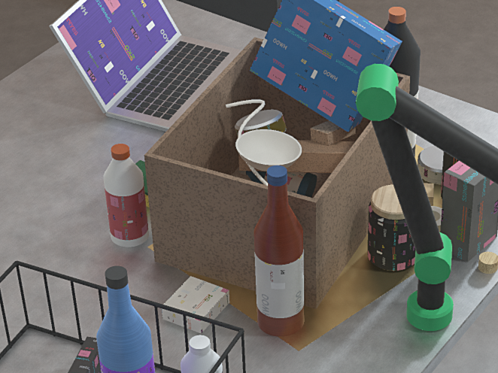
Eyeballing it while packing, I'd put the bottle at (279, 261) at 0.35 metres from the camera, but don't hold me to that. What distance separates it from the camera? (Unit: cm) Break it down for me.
Actual size ~ 7.4 cm
Edges: (254, 251), (302, 250)
Size in pixels = sqrt((302 - 254)**2 + (251 - 250)**2) = 48 px
Focal length ~ 1460 px
Depth = focal length * actual size / size in pixels = 1460 * 7.4 / 48 = 225.1 cm
